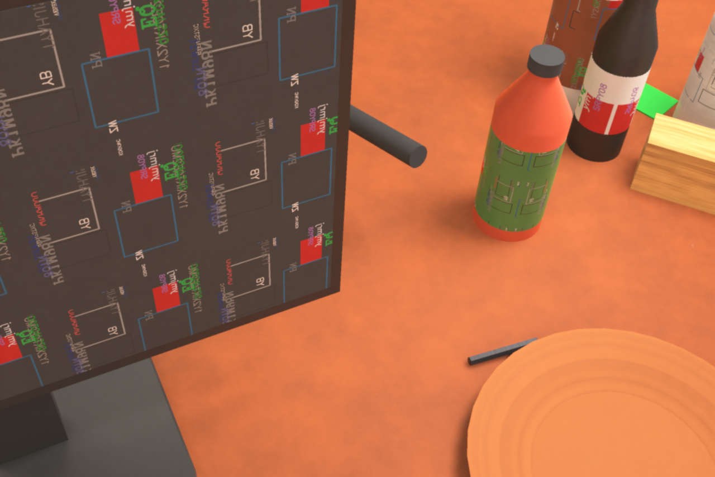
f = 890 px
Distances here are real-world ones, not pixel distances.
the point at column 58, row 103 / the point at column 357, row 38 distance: 26.4 in
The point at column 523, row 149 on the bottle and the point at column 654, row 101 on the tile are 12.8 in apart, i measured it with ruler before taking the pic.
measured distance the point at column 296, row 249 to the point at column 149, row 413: 7.8 in
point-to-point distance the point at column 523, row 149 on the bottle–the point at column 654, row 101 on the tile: 12.8 in
